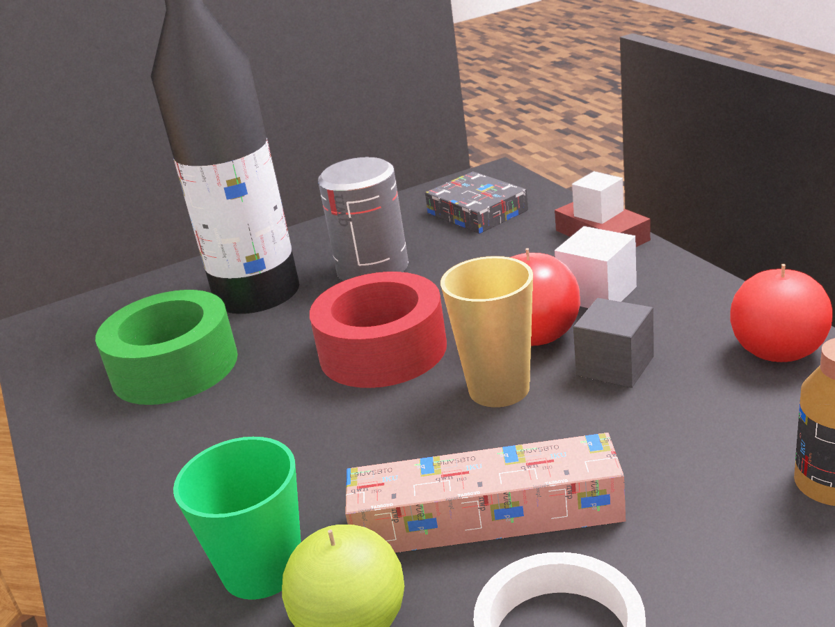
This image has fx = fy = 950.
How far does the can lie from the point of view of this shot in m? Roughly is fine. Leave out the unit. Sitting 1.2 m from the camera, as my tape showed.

1.2

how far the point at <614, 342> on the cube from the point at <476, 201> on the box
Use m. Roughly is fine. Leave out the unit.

0.45

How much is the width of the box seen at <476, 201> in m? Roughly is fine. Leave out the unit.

0.13

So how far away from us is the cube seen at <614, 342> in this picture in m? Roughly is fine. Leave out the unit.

0.97

